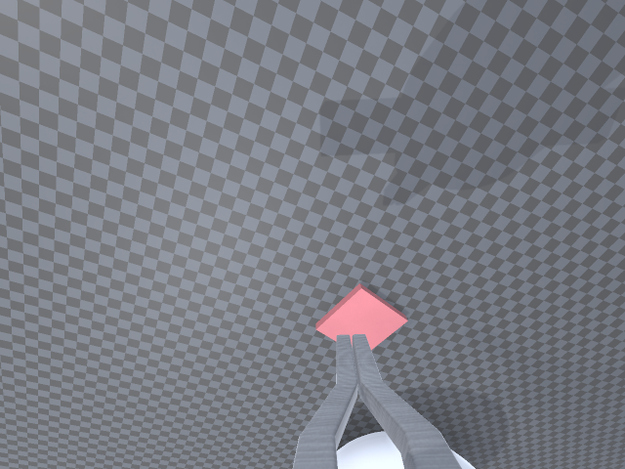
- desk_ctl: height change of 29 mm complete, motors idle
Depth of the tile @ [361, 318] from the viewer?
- I'd estimate 202 mm.
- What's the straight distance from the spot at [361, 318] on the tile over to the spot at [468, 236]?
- About 89 mm, straight-line.
